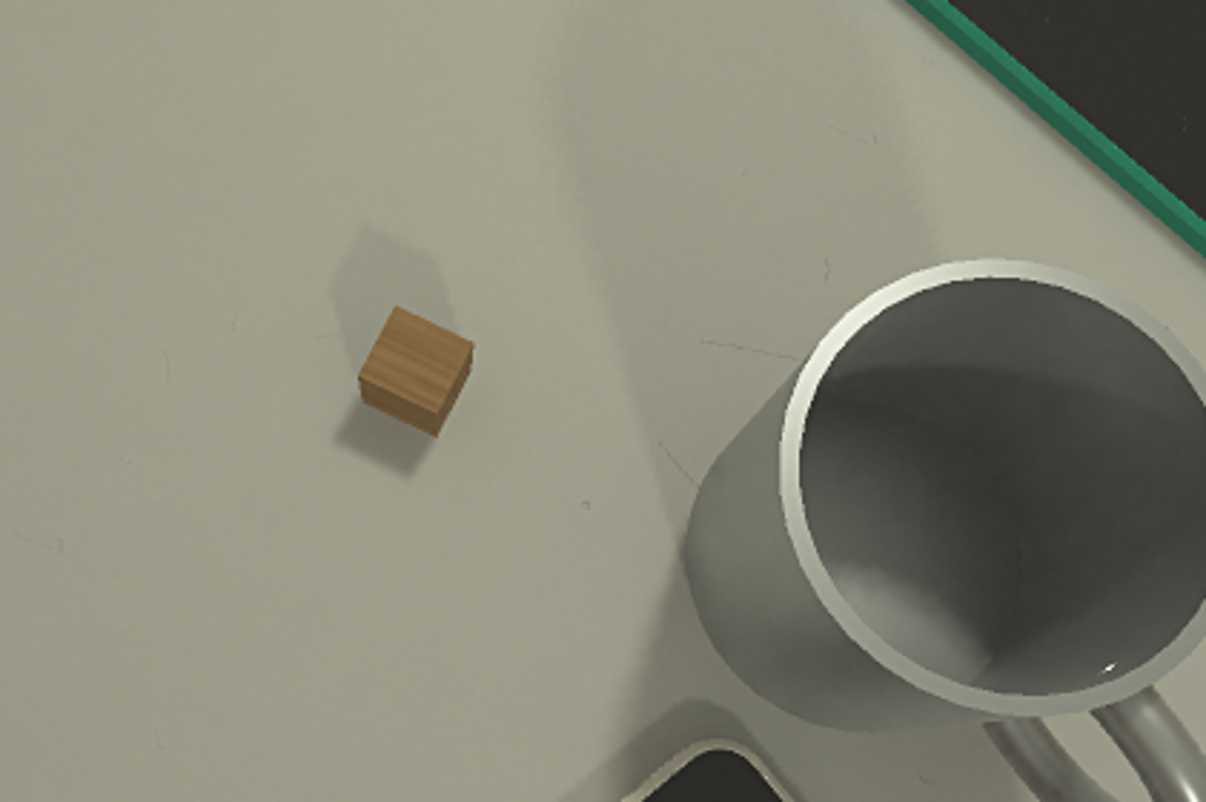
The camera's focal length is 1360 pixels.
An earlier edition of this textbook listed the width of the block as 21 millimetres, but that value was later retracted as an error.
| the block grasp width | 18 millimetres |
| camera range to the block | 272 millimetres |
